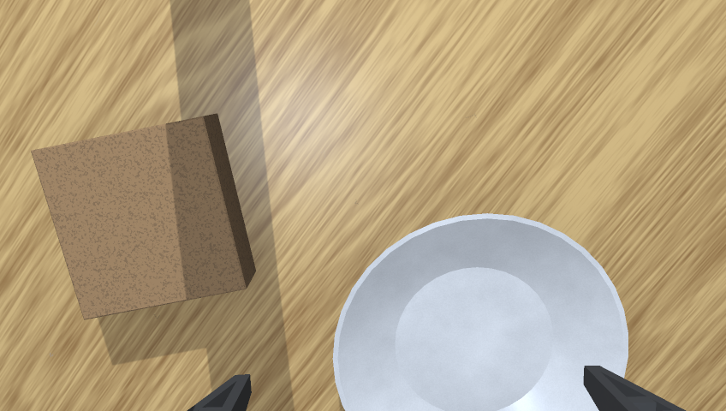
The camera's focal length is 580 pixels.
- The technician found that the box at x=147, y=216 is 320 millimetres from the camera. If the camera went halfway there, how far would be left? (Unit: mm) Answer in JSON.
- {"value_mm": 160}
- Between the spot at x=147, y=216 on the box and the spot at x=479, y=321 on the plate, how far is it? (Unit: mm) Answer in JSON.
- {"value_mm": 211}
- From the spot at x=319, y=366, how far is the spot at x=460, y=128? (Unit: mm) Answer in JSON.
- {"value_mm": 177}
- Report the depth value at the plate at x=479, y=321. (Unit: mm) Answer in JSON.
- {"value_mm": 367}
